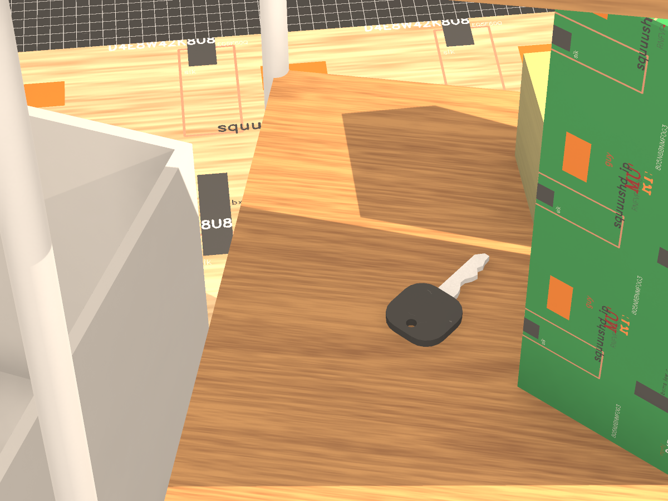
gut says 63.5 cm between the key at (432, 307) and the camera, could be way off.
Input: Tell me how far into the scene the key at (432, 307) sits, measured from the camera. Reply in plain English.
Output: The z-distance from the camera to the key at (432, 307) is 68 cm.
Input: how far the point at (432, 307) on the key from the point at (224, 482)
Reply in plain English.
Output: As the crow flies, the point at (432, 307) on the key to the point at (224, 482) is 10.7 cm.
